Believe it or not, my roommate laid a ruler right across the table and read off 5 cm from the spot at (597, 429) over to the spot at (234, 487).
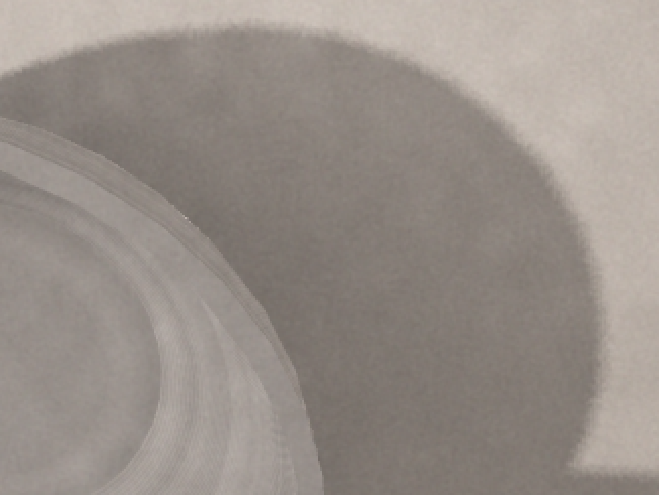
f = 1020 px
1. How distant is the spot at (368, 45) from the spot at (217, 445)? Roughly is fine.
It comes to 5 cm.
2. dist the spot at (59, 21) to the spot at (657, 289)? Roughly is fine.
I get 8 cm.
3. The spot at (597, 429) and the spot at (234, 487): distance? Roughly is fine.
You said it's 5 cm.
